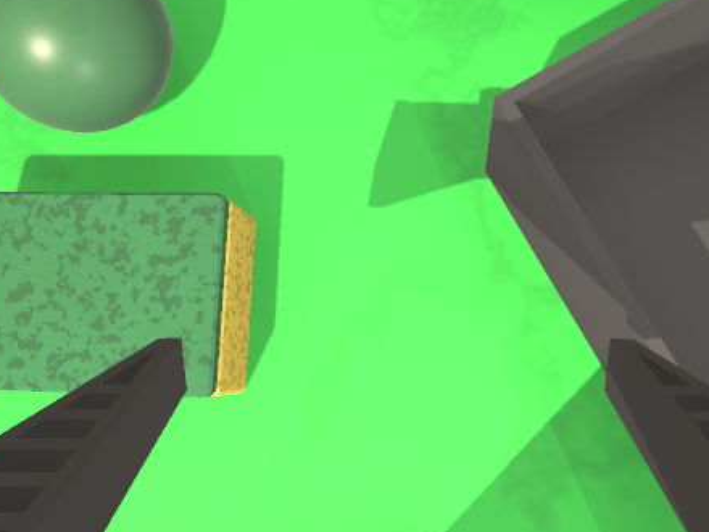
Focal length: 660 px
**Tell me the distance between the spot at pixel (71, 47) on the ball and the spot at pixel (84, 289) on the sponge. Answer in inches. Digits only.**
3.1

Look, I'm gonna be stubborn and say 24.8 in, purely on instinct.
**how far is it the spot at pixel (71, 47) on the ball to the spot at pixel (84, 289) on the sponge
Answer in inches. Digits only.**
3.1

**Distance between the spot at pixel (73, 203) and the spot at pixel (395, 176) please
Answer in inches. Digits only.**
4.5

